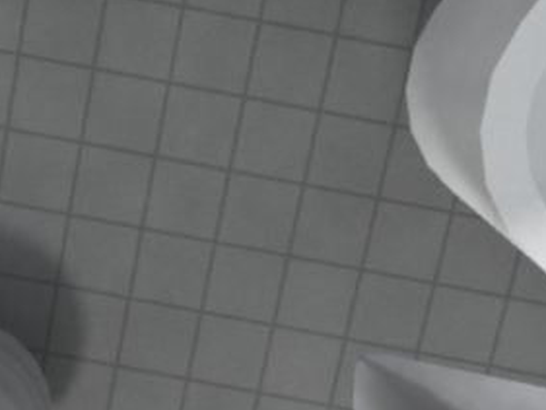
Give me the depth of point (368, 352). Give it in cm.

Around 21.3 cm

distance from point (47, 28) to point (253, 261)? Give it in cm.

Around 6.6 cm

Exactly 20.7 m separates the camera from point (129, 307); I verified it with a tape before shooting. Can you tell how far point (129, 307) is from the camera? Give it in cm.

It looks closer to 20.7 cm, so I'd double-check that 20.7 m.

